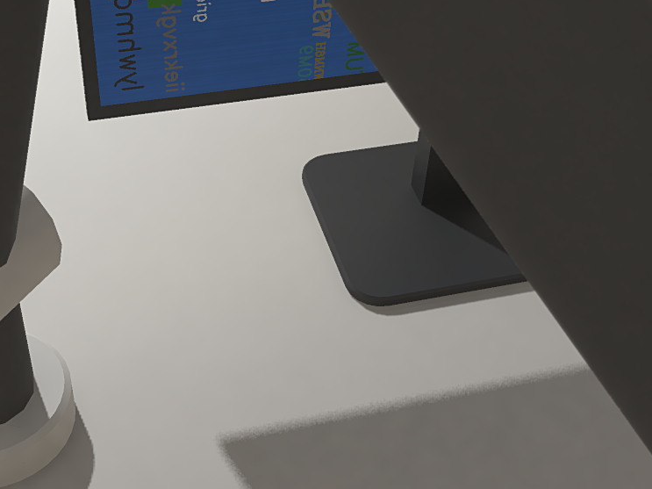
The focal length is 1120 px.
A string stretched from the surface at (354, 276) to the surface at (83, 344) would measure 20 centimeters.
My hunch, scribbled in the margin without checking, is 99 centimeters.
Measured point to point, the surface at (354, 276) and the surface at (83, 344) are 20 centimeters apart.
